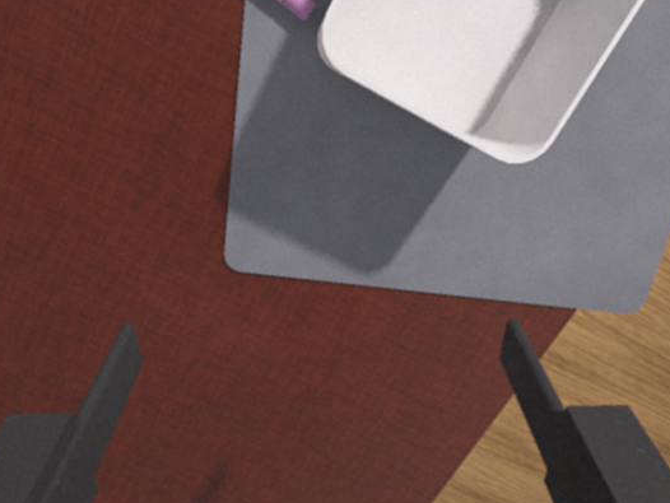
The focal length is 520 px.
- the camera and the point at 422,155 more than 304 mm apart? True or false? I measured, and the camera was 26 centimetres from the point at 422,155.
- False.
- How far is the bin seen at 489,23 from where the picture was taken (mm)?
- 237 mm.
